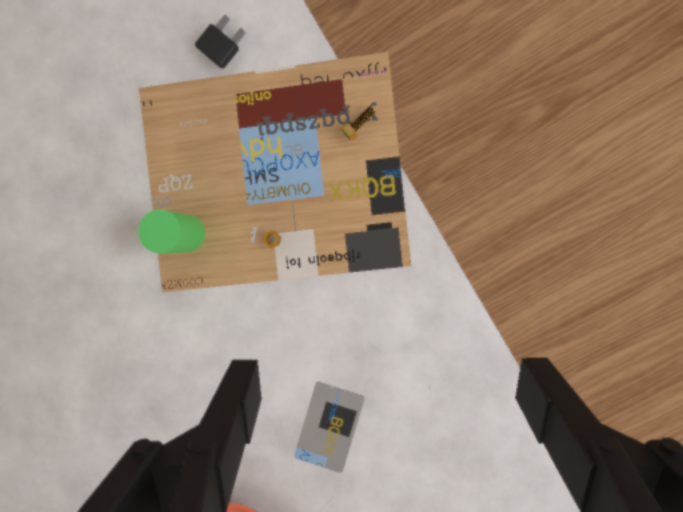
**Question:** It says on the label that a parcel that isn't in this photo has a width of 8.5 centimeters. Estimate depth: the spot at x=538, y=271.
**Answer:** approximately 117 centimeters

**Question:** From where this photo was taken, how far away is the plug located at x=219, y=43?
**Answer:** approximately 45.2 centimeters

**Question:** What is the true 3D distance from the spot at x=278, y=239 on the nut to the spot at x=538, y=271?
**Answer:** approximately 92.9 centimeters

